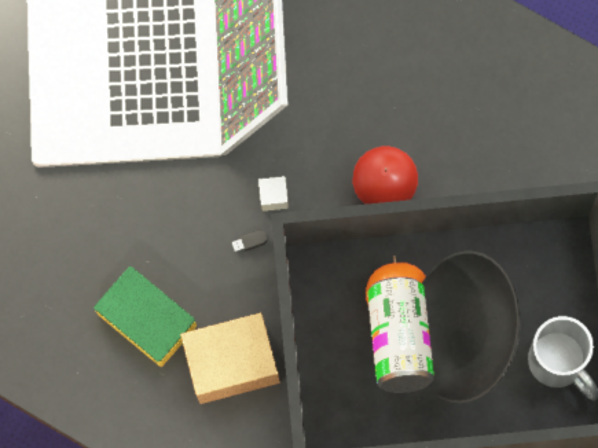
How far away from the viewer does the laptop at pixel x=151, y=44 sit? 2.79 m
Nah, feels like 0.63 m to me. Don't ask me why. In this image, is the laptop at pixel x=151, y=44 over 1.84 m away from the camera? yes
